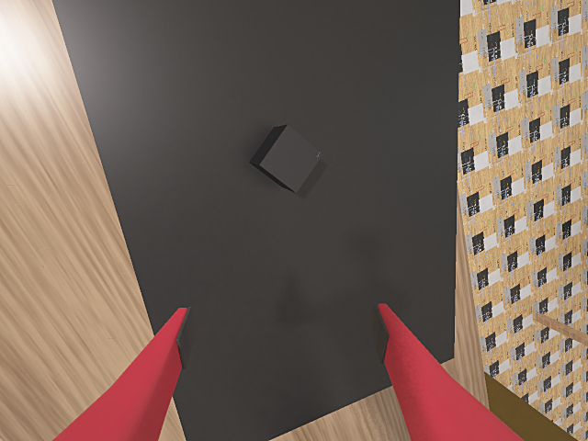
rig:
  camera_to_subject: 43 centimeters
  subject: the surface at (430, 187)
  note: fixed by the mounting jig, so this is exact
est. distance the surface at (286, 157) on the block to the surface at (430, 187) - 23.7 centimeters
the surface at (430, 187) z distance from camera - 43 centimeters
